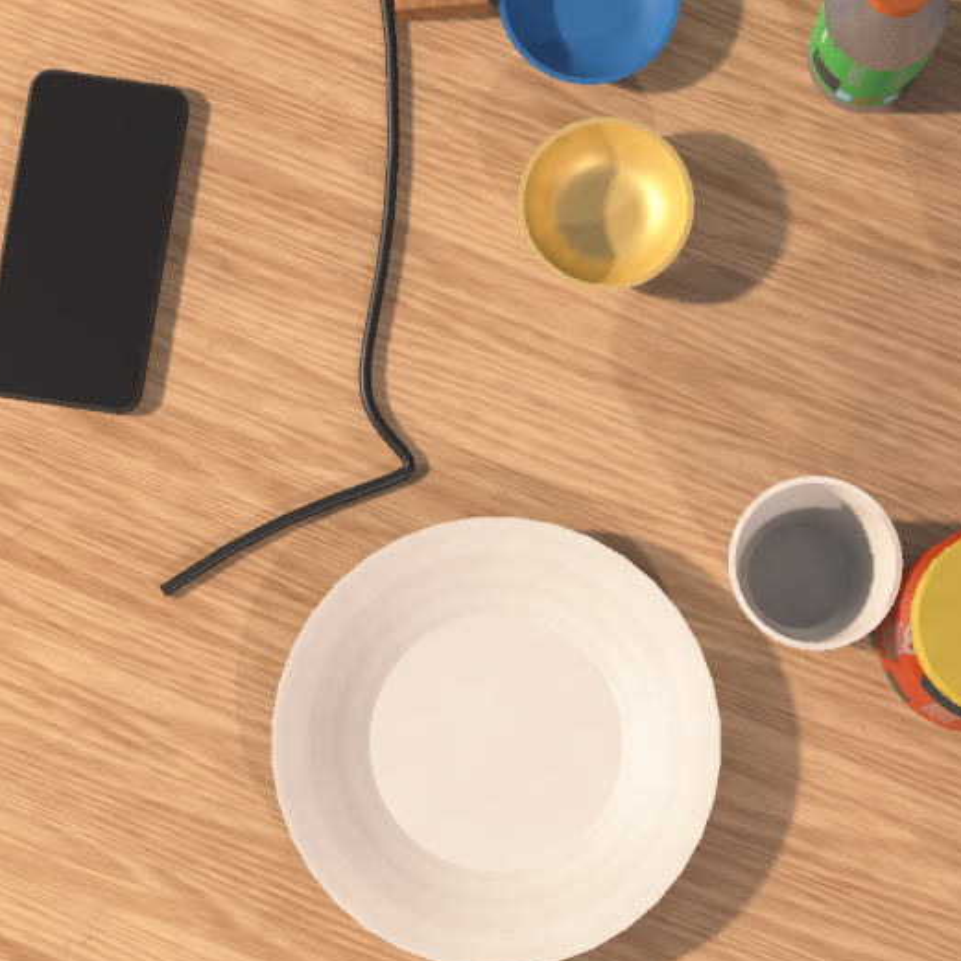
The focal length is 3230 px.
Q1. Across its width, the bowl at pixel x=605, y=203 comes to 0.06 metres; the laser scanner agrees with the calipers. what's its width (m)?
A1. The answer is 0.06 metres.

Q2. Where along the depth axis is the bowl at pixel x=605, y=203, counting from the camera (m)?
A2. 1.11 metres from the camera.

